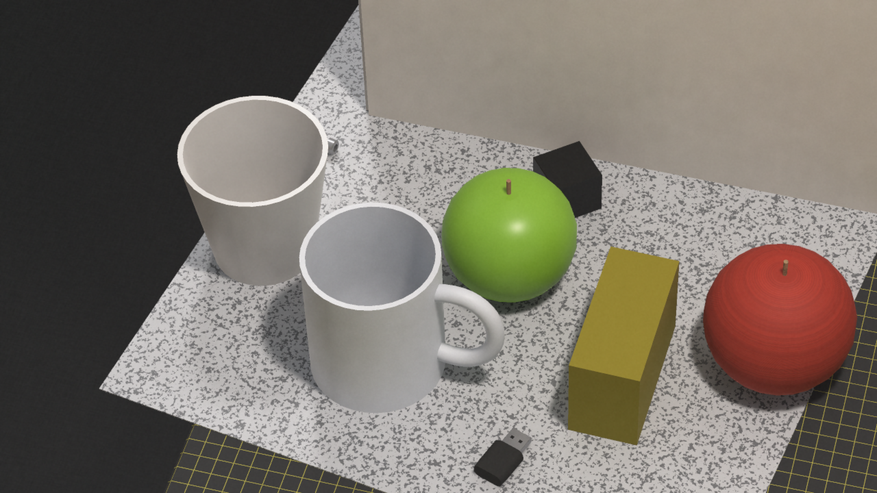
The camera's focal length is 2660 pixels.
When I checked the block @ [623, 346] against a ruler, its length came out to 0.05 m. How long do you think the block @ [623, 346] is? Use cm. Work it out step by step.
Actual size ≈ 5.0 cm (from the question)
Answer: 5.0 cm
